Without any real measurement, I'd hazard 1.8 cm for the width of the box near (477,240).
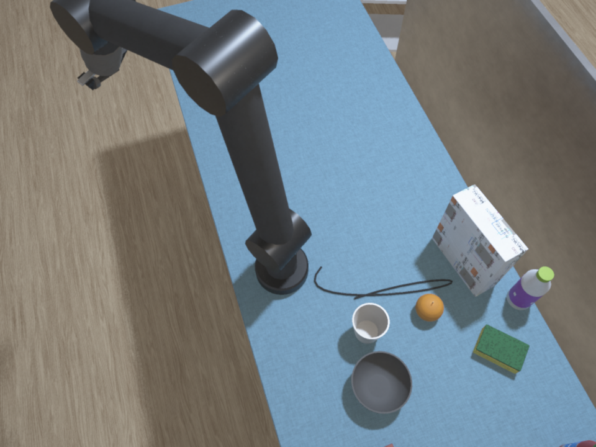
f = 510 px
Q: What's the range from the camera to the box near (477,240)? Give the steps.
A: True size ~ 18.2 cm
Edge pixels: (447, 206), (503, 275)
Apparent size = sqrt((503 - 447)**2 + (275 - 206)**2) = 89 px
Depth = focal length * true size / apparent size = 510 * 18.2 / 89 = 104.3 cm
